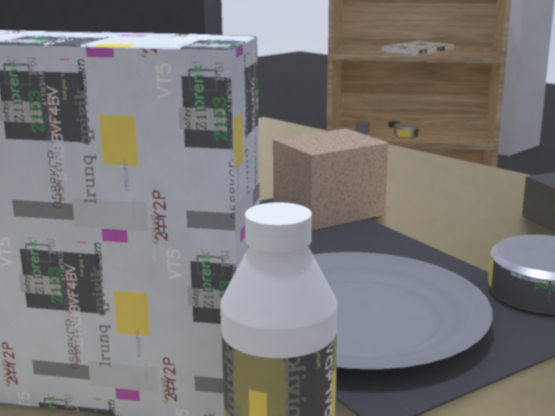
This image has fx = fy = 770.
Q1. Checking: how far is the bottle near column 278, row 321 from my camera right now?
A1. It's about 0.338 metres away.

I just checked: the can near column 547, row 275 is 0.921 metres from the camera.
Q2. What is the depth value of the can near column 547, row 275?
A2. Depth: 0.921 metres.

